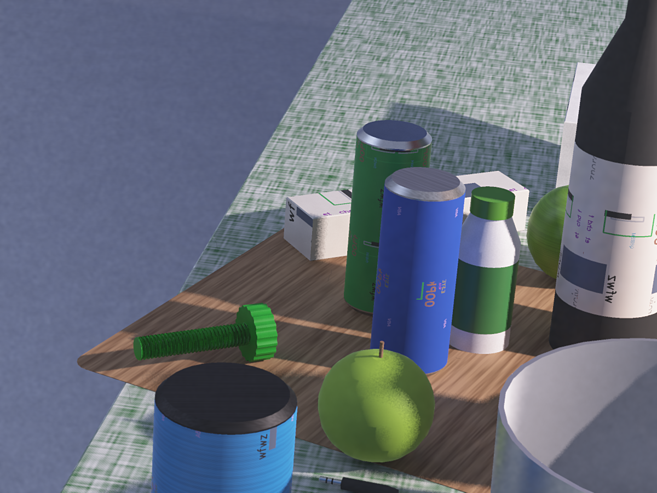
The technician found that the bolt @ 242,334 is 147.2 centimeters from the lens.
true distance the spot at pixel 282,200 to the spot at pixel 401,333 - 40.5 centimeters
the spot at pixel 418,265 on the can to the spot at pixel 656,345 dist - 25.2 centimeters
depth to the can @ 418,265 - 143.4 centimeters
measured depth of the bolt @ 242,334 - 147.2 centimeters
